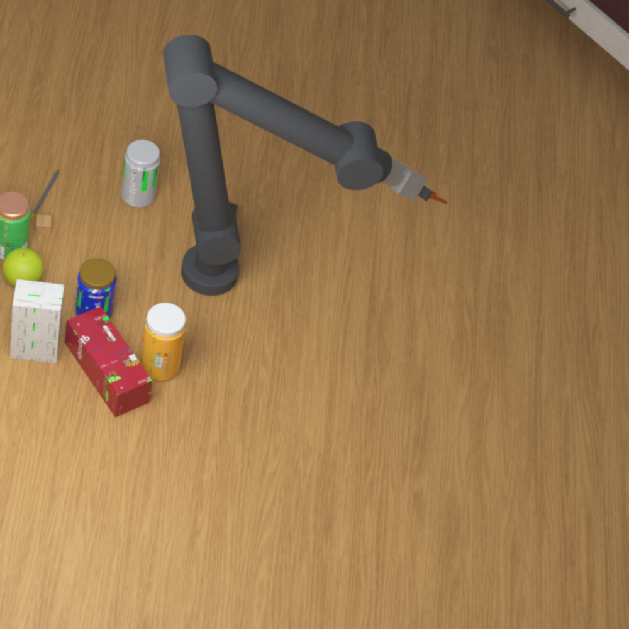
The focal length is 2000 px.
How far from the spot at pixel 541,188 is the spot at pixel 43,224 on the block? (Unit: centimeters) 105
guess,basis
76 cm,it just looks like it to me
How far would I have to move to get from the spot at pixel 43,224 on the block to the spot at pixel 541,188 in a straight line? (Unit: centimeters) 105
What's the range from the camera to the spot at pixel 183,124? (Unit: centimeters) 352
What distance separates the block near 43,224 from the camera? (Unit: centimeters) 388
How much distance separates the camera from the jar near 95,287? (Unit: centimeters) 369
